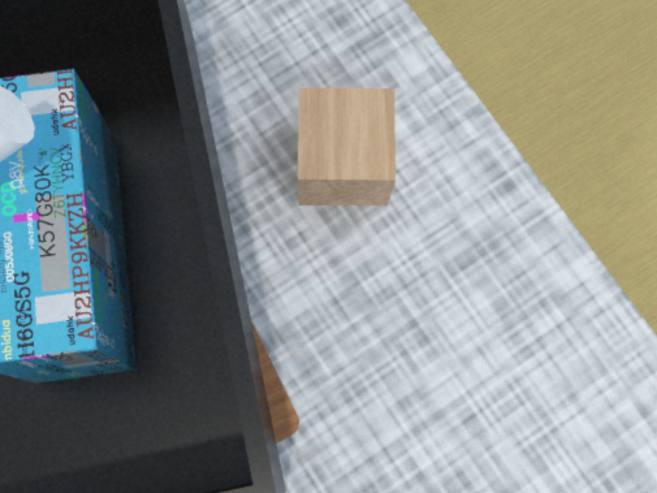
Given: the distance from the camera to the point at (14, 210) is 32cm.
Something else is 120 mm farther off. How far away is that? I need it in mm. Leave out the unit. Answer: 440
